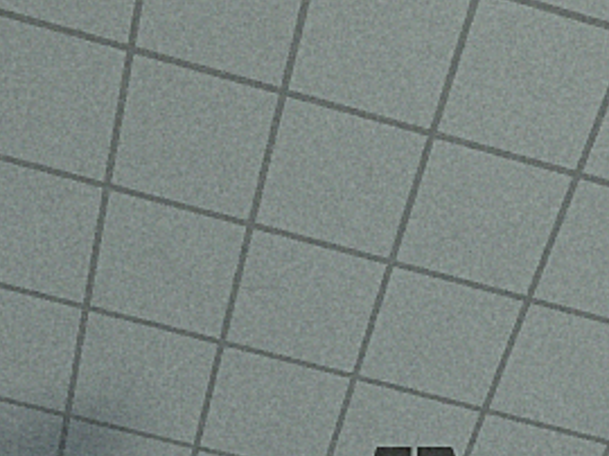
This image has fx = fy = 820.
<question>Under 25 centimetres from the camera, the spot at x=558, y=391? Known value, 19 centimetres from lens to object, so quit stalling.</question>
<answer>Yep</answer>
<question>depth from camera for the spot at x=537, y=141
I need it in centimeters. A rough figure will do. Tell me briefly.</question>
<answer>16 centimetres from the camera.</answer>
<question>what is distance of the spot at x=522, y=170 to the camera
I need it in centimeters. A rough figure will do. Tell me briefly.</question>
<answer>It's 17 centimetres away.</answer>
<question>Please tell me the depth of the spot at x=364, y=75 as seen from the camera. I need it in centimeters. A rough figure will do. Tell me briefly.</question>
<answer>That's 16 centimetres.</answer>
